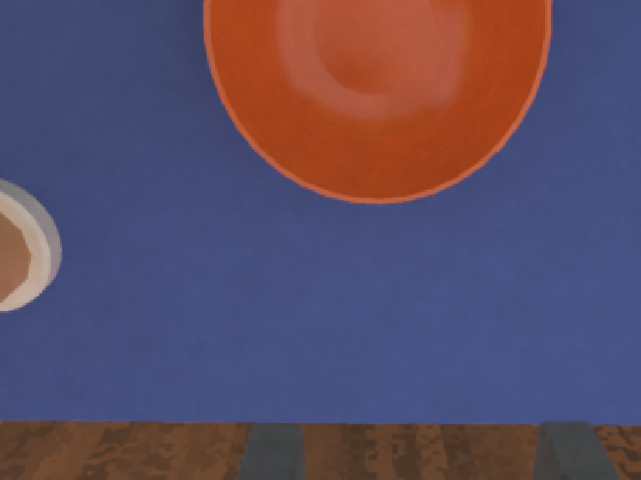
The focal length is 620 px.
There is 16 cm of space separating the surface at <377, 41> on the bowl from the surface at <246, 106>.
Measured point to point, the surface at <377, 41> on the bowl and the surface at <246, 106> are 16 cm apart.
